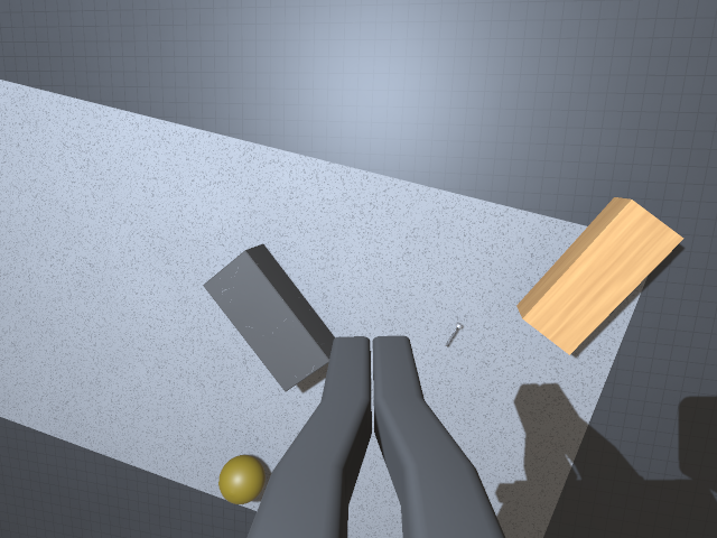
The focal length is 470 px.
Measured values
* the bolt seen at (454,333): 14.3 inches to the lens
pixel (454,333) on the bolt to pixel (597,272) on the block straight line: 4.4 inches
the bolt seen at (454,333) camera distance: 14.3 inches
